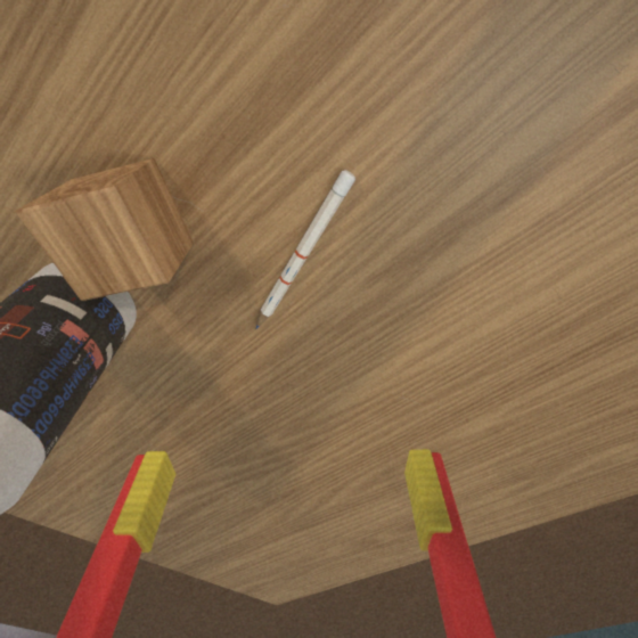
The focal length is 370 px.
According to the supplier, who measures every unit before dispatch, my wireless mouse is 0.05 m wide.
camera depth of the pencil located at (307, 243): 0.18 m.
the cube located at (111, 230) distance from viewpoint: 0.14 m.
